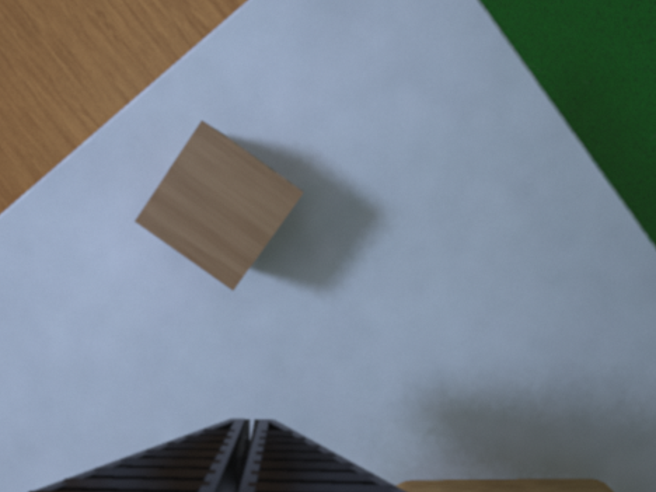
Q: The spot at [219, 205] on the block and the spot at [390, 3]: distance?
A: 0.106 m or so.
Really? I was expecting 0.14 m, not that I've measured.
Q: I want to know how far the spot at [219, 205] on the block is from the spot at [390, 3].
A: 0.106 m or so.
